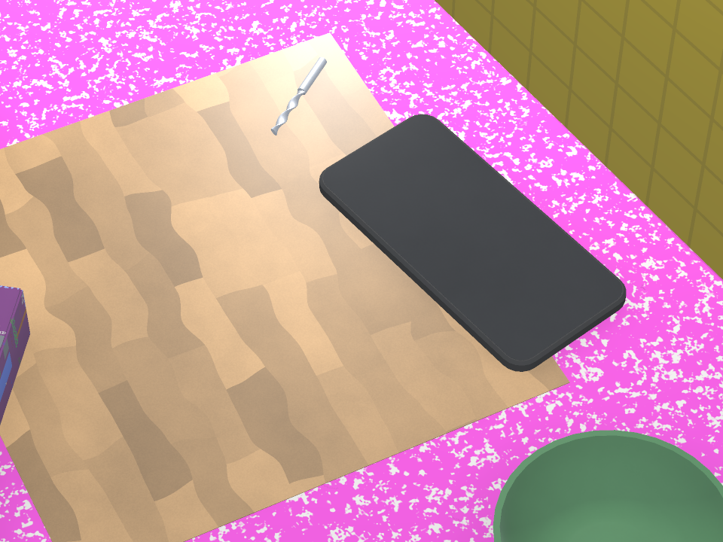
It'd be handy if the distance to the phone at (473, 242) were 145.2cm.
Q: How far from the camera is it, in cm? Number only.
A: 115.5
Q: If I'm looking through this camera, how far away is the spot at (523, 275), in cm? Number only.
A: 114.2
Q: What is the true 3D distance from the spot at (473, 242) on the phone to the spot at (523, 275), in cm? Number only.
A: 3.2
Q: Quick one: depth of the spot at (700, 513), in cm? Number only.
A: 104.8
